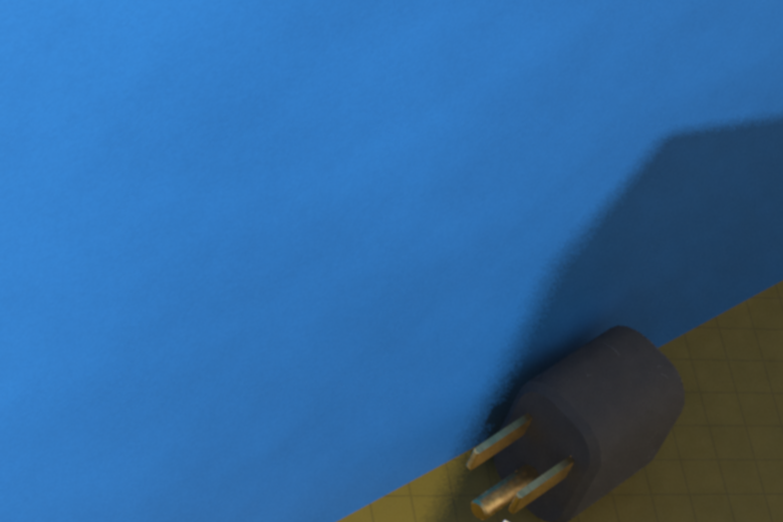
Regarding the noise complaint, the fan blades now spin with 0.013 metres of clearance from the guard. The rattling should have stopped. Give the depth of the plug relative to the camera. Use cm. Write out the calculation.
True size ≈ 5.1 cm
Opposite edges: (471, 506), (671, 363)
Apparent size = sqrt((671 - 471)^2 + (506 - 363)^2) = 246 px
Focal length ≈ 2430 px
Distance = focal length * true size / apparent size = 2430 * 5.1 / 246 = 50.4 cm
